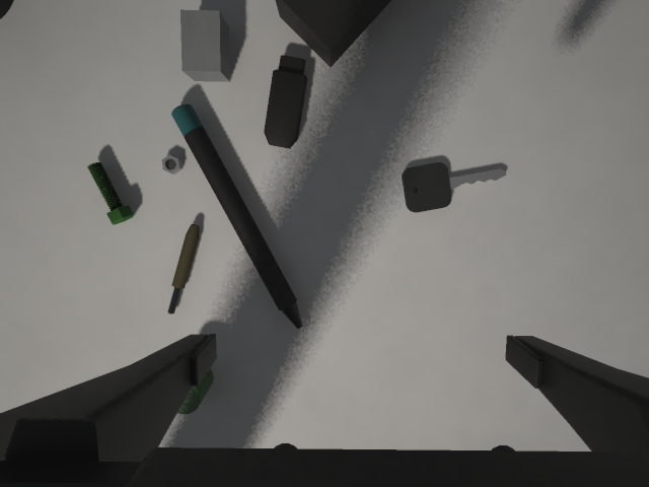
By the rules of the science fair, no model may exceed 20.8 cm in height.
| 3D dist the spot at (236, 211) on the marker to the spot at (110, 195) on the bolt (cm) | 7.4 |
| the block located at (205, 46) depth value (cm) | 20.2 |
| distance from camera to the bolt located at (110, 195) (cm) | 22.4 |
